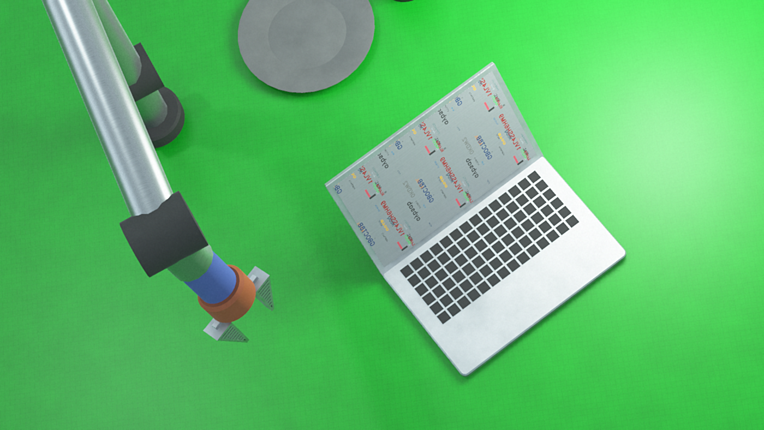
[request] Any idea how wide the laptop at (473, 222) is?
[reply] approximately 0.31 m
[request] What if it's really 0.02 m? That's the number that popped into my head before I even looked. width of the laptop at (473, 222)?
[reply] approximately 0.31 m
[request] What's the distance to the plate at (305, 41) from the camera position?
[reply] approximately 2.99 m
